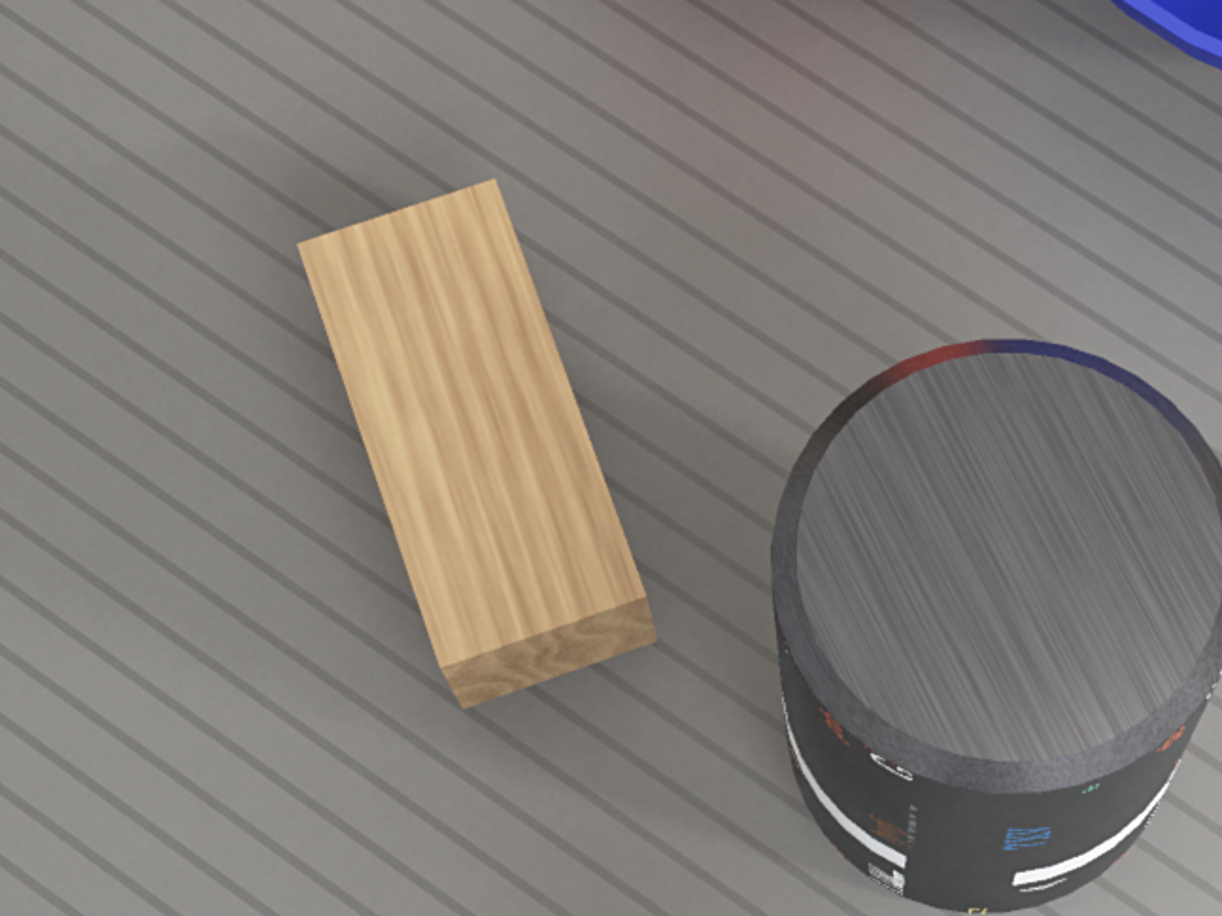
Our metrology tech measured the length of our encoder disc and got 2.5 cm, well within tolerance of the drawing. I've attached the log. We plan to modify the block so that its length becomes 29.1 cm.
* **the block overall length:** 9.4 cm
